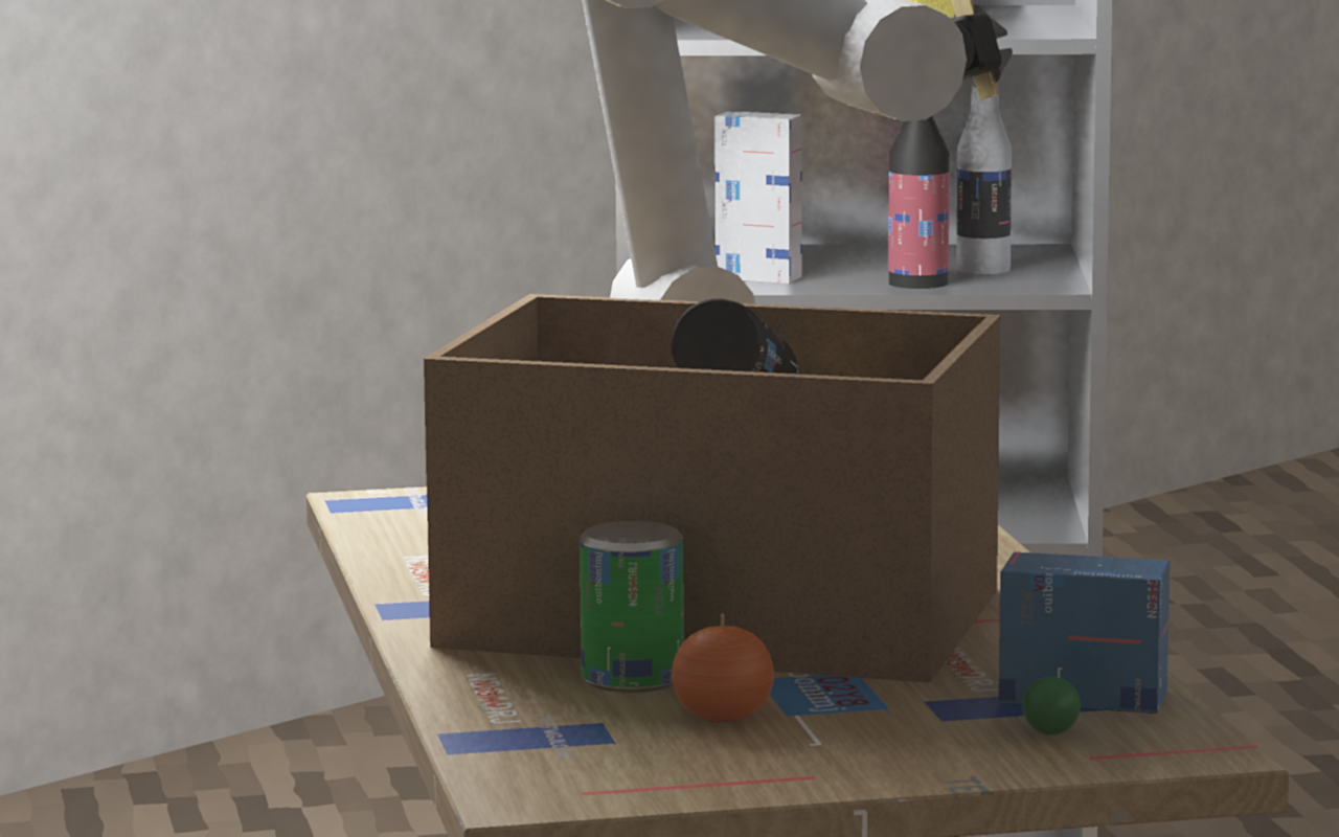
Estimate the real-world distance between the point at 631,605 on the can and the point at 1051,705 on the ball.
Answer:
approximately 0.31 m
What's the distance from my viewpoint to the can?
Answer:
approximately 2.74 m
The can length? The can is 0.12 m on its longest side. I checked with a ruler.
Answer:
0.12 m
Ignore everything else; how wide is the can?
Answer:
approximately 0.07 m
